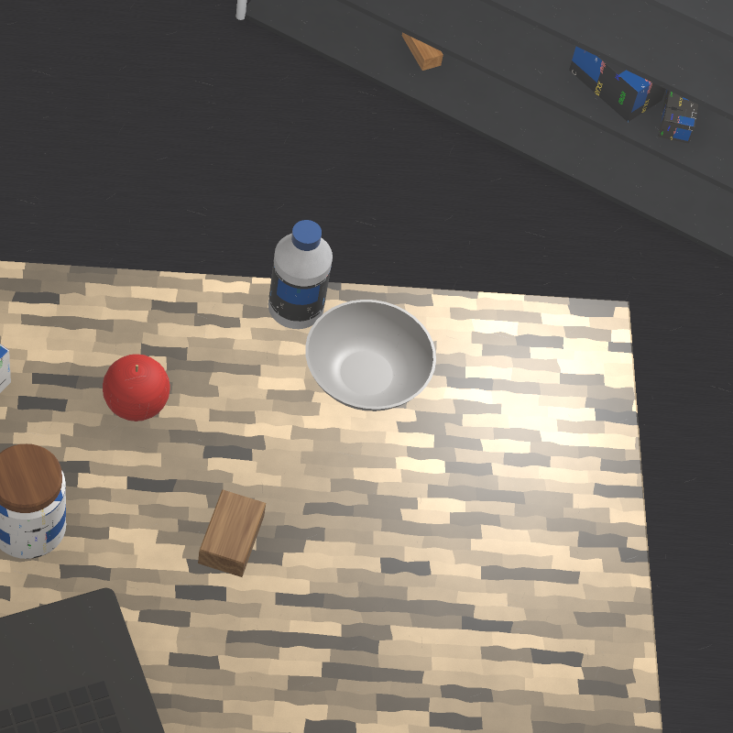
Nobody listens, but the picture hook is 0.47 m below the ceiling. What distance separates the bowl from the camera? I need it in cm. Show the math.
Physical size ≈ 13.6 cm
Edge pixels: (305, 355), (435, 355)
Size in pixels = 435 - 305 = 130 px
Focal length ≈ 2080 px
Depth = focal length * physical size / size in pixels = 2080 * 13.6 / 130 = 217.6 cm
